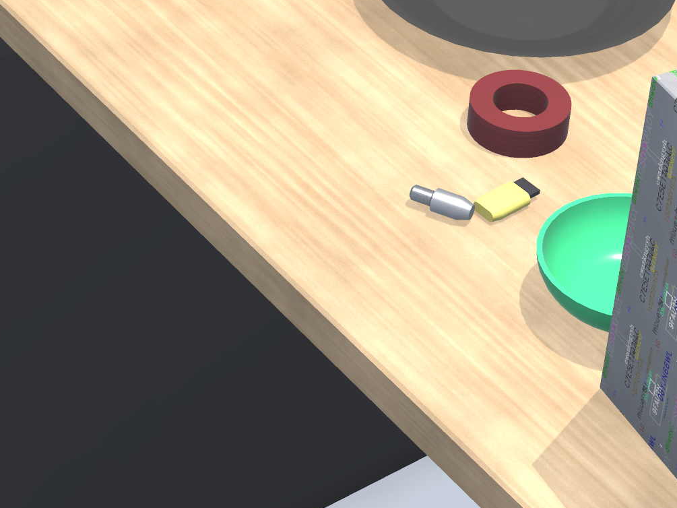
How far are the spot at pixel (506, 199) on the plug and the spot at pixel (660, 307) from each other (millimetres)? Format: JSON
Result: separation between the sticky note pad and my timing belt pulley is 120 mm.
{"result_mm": 193}
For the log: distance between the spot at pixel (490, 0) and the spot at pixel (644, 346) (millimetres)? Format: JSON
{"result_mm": 367}
